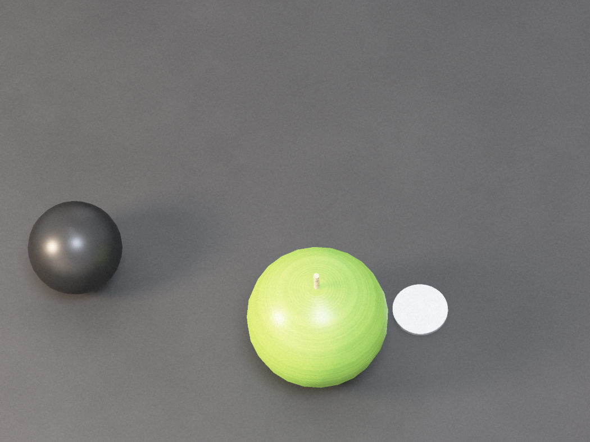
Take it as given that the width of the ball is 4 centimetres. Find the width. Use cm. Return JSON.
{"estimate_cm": 4}
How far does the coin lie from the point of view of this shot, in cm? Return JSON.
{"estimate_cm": 95.2}
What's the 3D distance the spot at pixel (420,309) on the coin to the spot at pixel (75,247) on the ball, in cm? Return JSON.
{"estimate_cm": 15.2}
